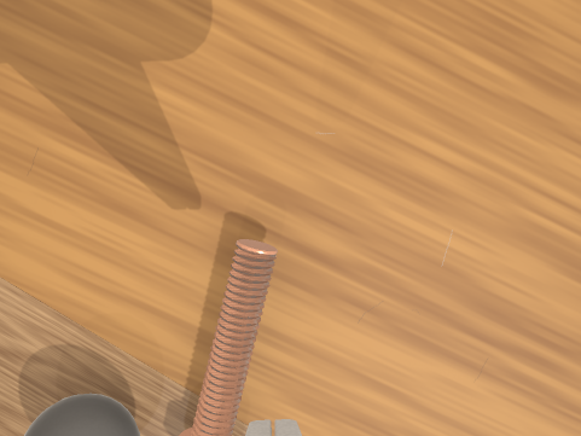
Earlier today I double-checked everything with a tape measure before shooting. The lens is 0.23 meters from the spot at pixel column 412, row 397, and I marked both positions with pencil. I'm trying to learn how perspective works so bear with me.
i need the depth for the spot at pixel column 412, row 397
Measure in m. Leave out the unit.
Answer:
0.23
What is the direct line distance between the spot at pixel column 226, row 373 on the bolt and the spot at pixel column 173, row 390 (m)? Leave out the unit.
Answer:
0.04
